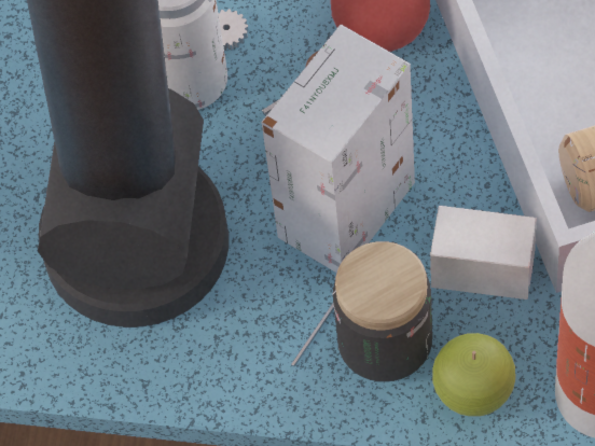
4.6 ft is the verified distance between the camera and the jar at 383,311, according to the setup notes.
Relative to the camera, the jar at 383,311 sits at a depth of 4.6 ft.
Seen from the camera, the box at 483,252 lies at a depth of 4.8 ft.
